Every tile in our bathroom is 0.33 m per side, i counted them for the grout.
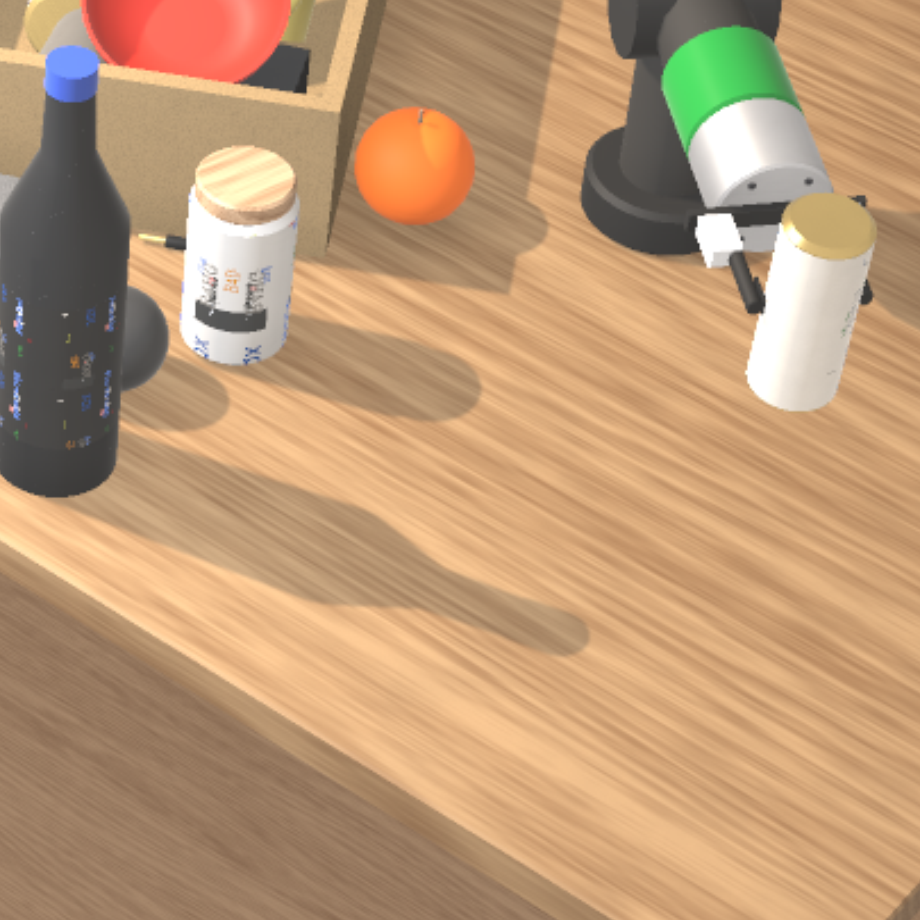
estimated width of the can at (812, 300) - 0.05 m
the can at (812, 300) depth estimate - 2.18 m
